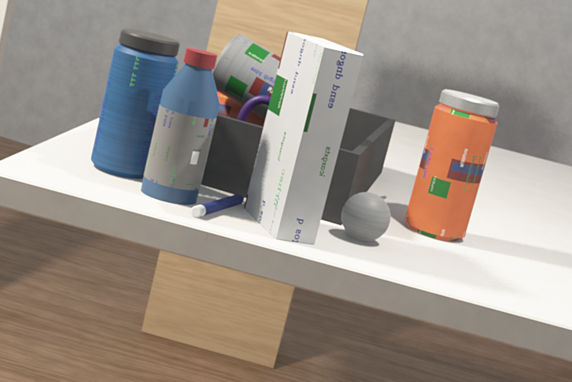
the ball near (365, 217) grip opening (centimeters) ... 4.7
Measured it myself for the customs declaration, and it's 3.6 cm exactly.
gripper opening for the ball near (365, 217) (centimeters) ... 3.6
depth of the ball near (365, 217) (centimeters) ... 75.3
